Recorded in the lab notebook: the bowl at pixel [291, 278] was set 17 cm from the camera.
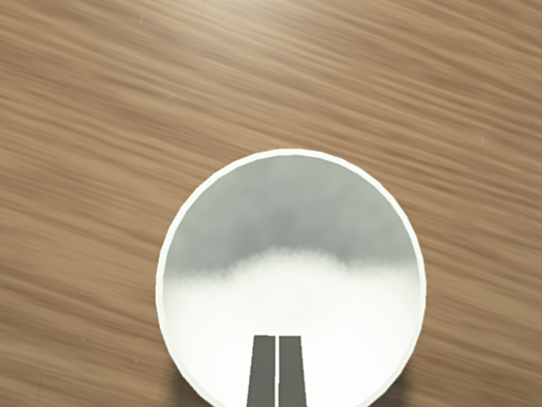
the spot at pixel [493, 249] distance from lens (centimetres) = 18.4
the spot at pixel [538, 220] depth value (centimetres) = 18.9
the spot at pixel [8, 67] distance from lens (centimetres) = 17.8
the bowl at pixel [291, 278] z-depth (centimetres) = 17
